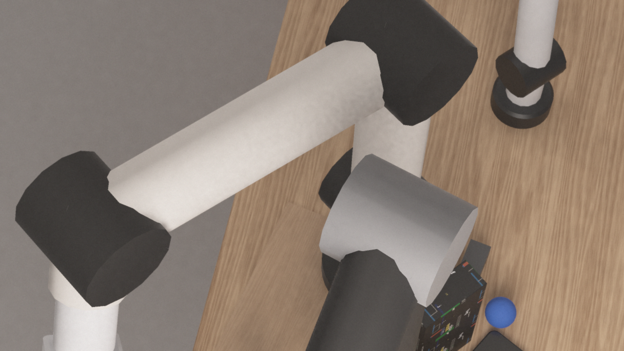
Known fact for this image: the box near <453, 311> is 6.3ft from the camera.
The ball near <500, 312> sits 6.8ft from the camera.
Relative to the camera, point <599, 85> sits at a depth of 7.5ft.
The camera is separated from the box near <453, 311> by 6.3ft.
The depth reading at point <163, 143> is 5.3ft.
